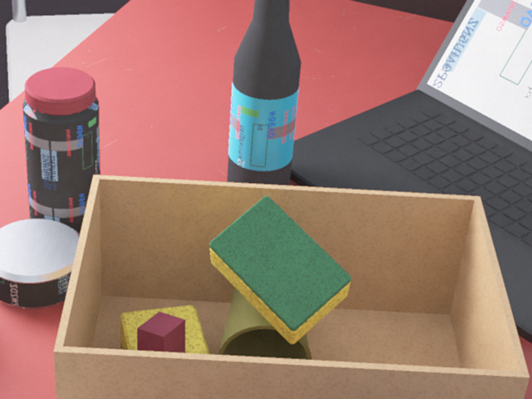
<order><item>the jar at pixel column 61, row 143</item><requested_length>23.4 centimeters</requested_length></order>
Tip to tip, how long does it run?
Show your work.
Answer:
Depth ≈ 95.9 cm
Endpoints: (60, 67), (63, 223)
Span in pixels = √((63 − 60)² + (223 − 67)²) = 156 px
Focal length ≈ 1120 px
Physical span = depth × span in pixels ÷ focal length = 95.9 × 156 ÷ 1120 = 13.4 cm
